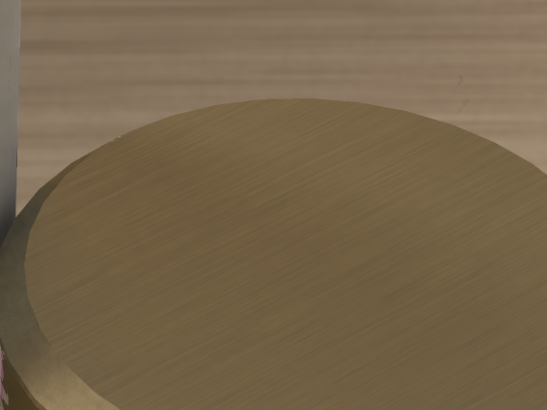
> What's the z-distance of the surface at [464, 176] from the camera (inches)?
16.9
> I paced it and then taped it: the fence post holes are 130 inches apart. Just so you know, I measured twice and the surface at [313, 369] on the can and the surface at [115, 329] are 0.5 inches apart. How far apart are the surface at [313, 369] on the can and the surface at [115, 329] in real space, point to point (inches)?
0.5
